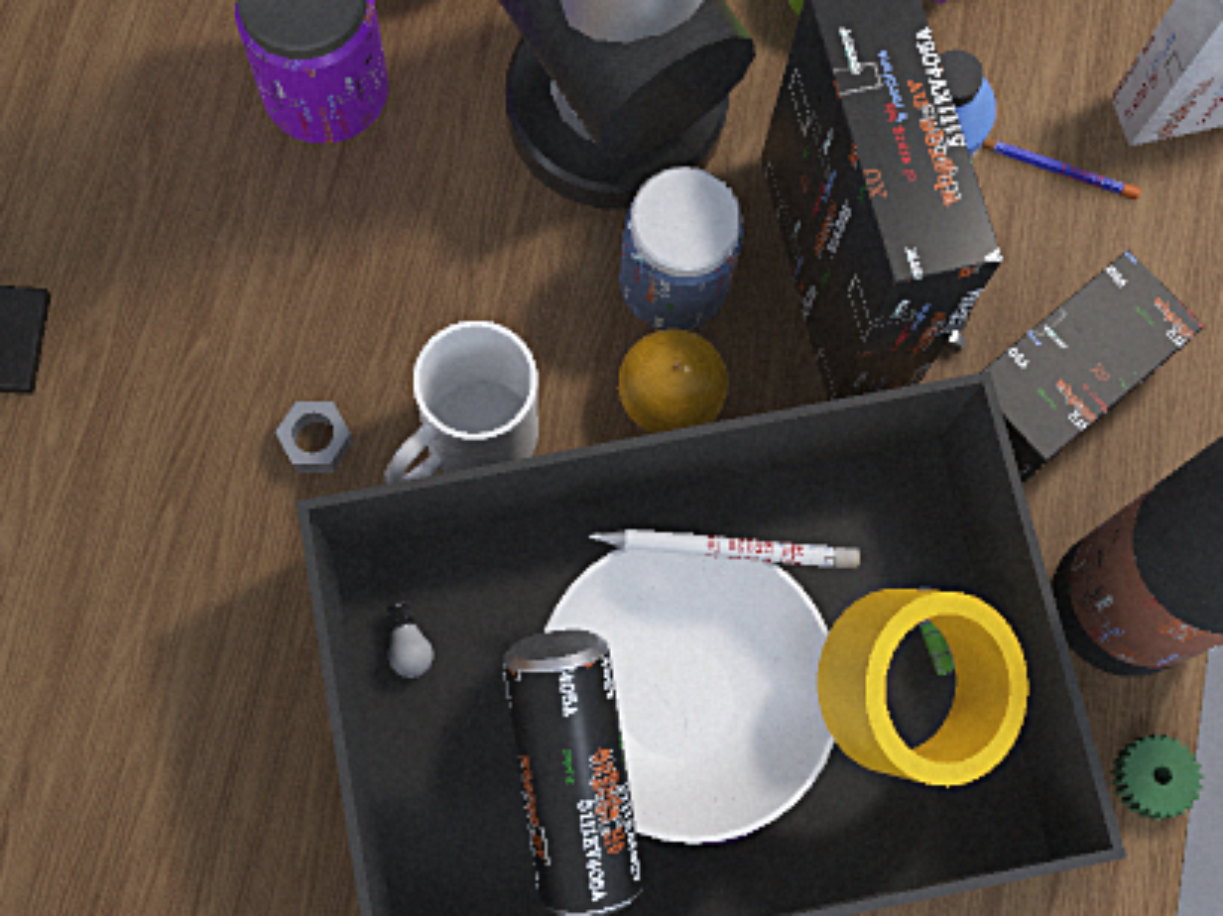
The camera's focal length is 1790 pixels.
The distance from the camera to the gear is 1002 millimeters.
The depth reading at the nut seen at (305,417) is 1069 millimeters.
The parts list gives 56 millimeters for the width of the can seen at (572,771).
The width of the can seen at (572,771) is 56 millimeters.
